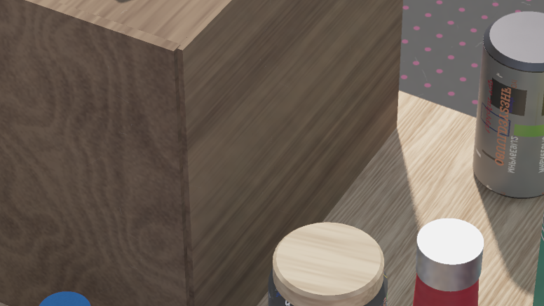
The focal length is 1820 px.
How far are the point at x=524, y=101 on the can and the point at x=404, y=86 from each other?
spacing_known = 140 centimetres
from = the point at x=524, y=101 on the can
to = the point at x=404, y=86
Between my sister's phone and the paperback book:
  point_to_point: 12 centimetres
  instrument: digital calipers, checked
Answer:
140 centimetres
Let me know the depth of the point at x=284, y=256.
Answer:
104.4 centimetres
